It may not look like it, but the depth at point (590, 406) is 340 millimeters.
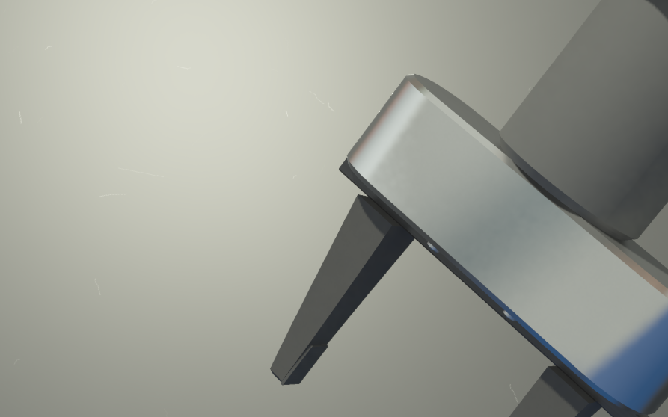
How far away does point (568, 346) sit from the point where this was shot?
328 millimeters
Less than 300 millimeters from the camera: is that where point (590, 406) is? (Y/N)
N
